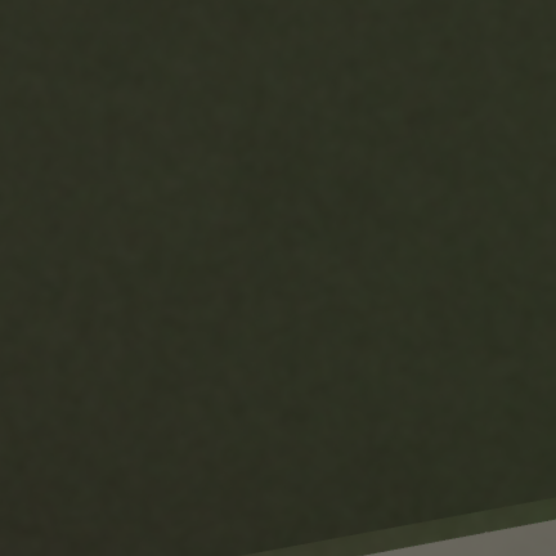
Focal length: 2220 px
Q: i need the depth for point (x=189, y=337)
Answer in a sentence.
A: The camera sees point (x=189, y=337) at a depth of 718 millimetres.
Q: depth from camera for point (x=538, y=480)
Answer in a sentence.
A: The distance between the lens and point (x=538, y=480) is 803 millimetres.
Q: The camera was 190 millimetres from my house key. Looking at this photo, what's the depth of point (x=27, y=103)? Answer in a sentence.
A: The distance from the camera to point (x=27, y=103) is 652 millimetres.
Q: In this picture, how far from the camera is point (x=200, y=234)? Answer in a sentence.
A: The distance between the lens and point (x=200, y=234) is 697 millimetres.
